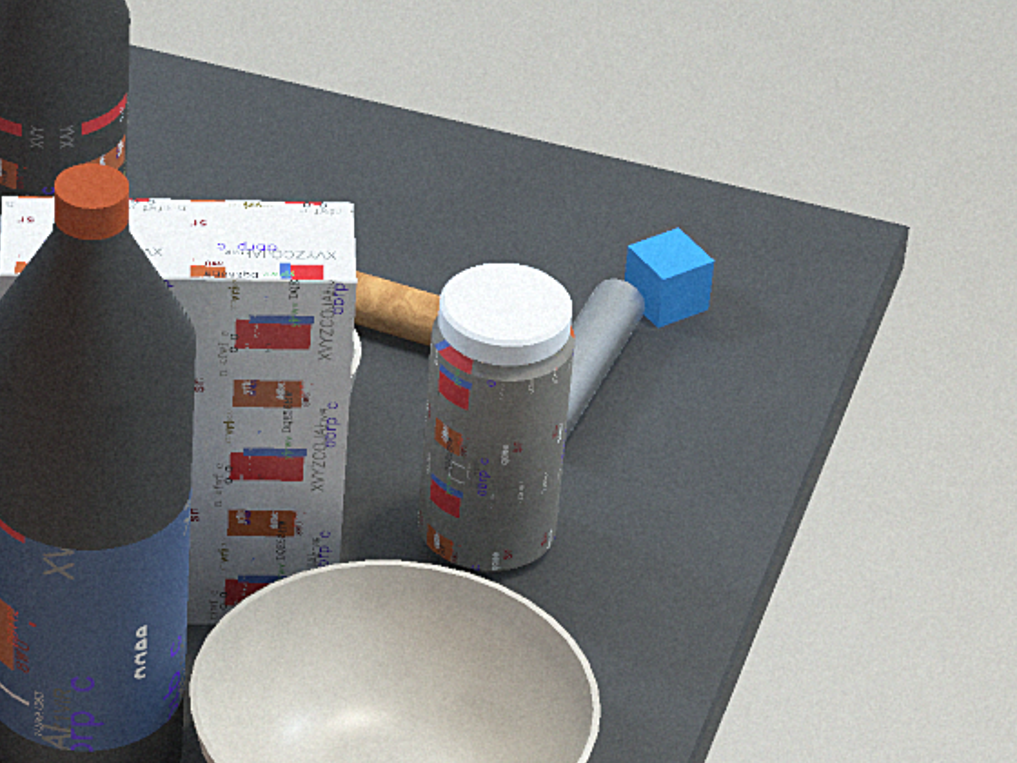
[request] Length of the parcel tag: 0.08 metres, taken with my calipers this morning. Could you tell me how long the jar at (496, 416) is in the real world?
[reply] 0.15 metres
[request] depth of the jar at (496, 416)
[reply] 2.11 metres
